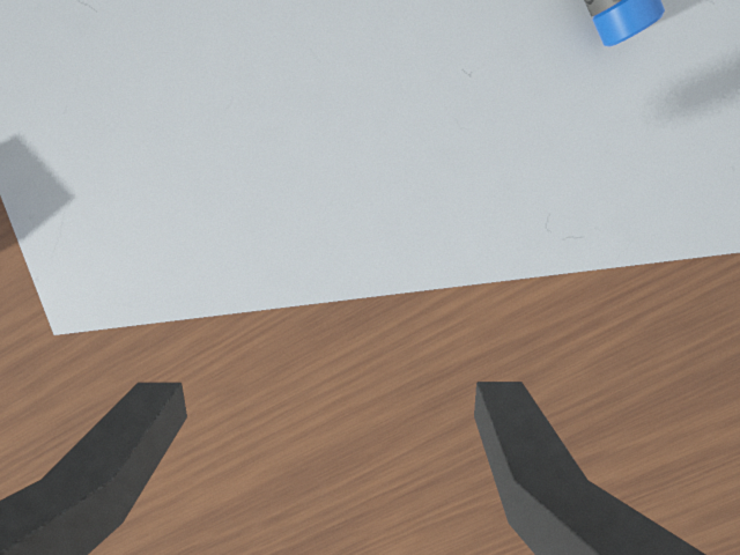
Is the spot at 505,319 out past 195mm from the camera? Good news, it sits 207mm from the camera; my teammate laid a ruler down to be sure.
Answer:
yes
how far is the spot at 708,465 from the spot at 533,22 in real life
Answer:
It comes to 222mm.
